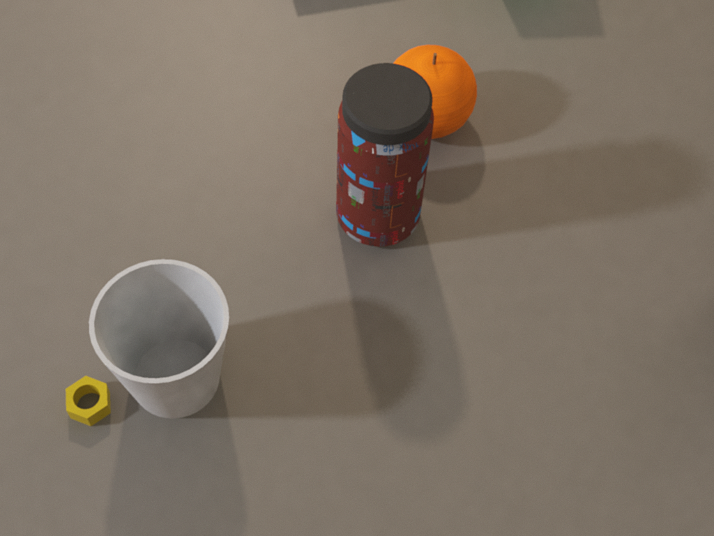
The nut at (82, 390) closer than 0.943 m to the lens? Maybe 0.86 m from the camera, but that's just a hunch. yes
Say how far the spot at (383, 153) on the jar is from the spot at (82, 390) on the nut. The vector from the spot at (383, 153) on the jar to the spot at (82, 390) on the nut has a length of 0.245 m.
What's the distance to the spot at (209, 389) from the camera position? The range from the camera to the spot at (209, 389) is 0.684 m.
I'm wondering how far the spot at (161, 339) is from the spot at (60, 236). A string stretched from the spot at (60, 236) to the spot at (161, 339) would measure 0.114 m.
